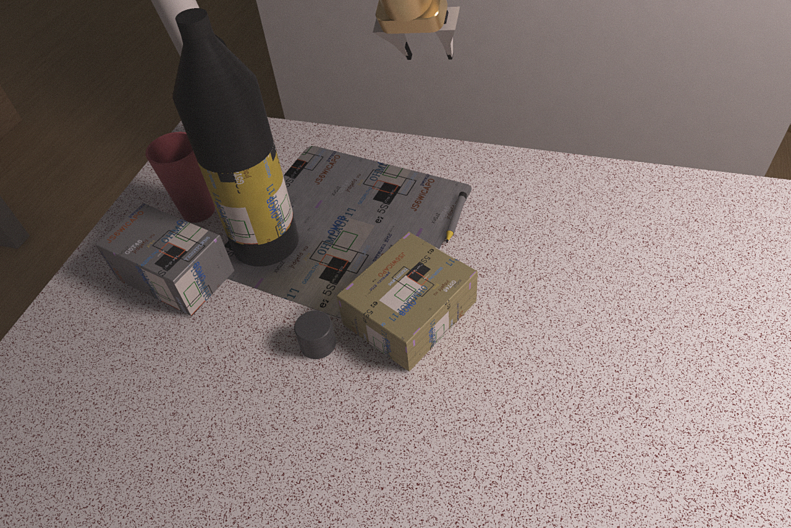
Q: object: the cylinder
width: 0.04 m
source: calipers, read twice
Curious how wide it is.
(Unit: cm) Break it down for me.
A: Physical span ~ 4.0 cm, as given
No estimate is needed, so the answer is 4.0 cm.
